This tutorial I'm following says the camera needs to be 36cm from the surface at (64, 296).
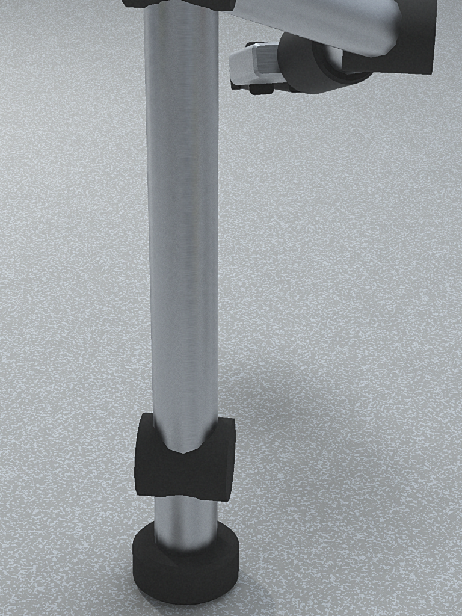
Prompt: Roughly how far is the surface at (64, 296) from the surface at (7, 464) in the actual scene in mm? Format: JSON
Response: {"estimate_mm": 387}

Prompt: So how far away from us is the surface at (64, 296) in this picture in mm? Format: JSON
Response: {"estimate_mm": 1678}

